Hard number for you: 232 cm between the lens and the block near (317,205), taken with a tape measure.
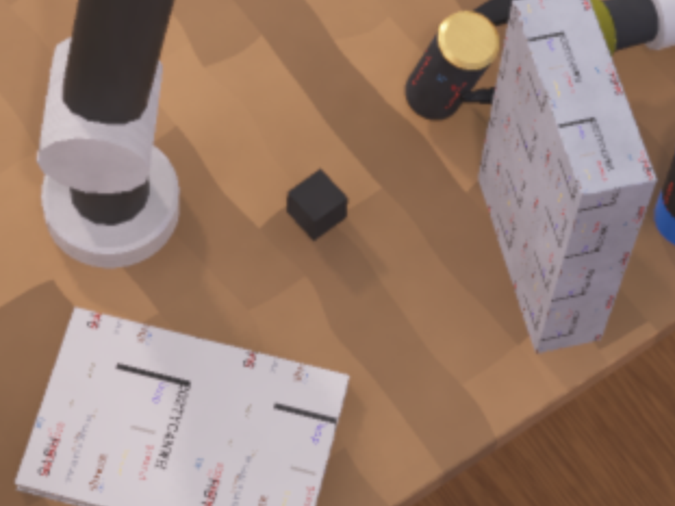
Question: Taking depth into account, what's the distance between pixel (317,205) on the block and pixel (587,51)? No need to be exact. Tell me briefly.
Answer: Straight line: 40 cm.

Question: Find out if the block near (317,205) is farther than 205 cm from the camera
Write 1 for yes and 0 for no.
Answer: 1

